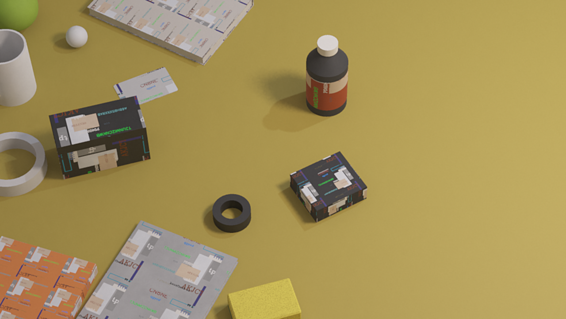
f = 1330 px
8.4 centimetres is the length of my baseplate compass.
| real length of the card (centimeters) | 9 |
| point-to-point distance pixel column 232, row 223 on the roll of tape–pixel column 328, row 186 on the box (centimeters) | 15 |
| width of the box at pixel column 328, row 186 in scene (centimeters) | 9 |
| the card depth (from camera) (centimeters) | 203 |
